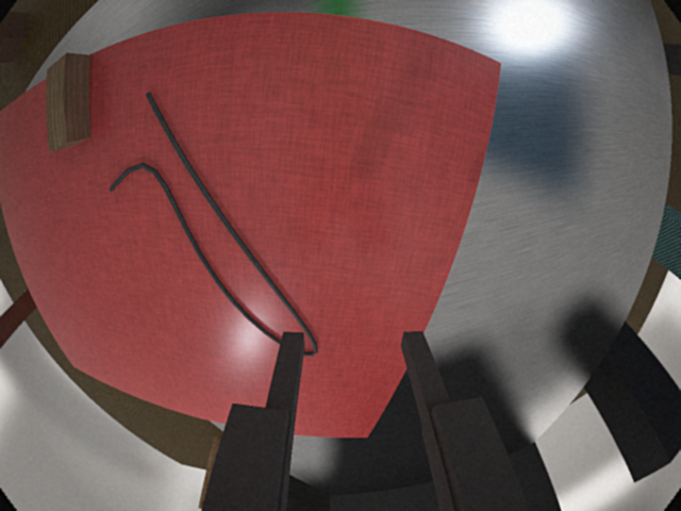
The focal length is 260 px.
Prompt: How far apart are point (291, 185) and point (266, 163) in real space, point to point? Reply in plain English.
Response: Close to 0.019 m.

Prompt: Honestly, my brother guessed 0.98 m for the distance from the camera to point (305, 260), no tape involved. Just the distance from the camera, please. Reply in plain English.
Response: Roughly 0.165 m from the viewpoint.

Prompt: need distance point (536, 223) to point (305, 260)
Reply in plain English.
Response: roughly 0.177 m

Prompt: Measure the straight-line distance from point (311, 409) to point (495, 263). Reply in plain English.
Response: The distance is about 0.247 m.

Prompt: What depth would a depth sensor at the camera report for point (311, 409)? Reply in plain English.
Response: Estimated at 0.26 m.

